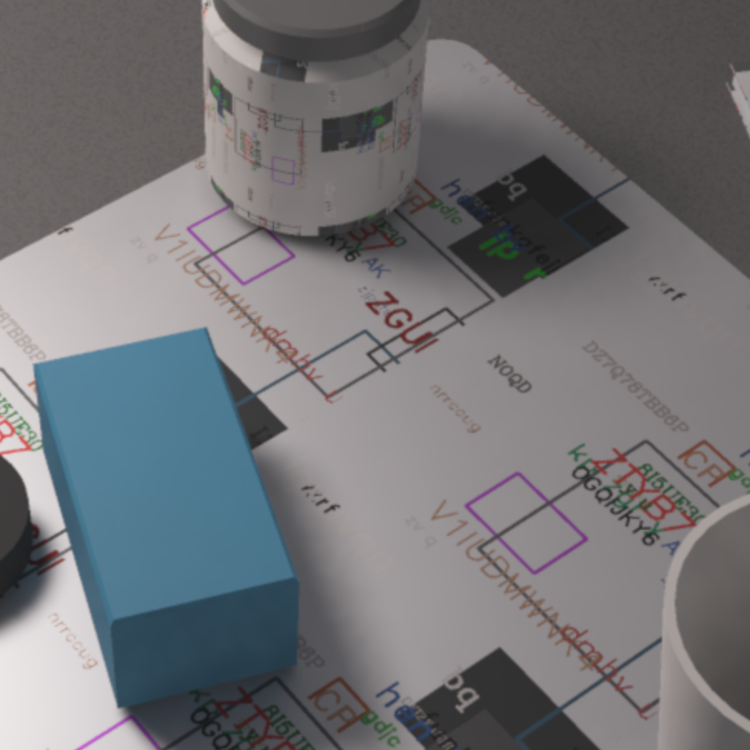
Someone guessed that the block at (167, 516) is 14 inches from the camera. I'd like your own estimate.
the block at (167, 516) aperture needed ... 2.6 inches.
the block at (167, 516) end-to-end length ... 4.7 inches.
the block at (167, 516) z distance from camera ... 28.1 inches.
